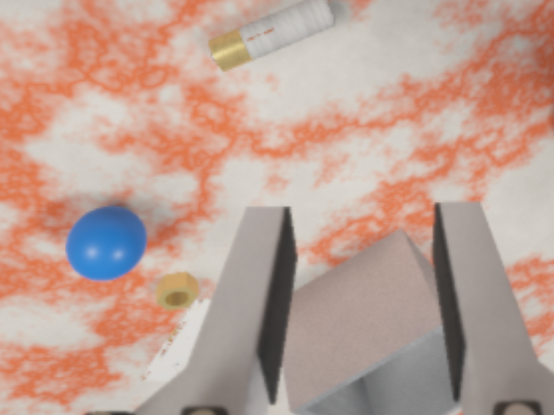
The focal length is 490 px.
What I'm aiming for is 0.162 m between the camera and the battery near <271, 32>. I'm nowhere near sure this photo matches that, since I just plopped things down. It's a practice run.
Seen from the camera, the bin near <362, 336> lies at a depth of 0.29 m.
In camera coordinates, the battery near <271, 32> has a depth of 0.187 m.
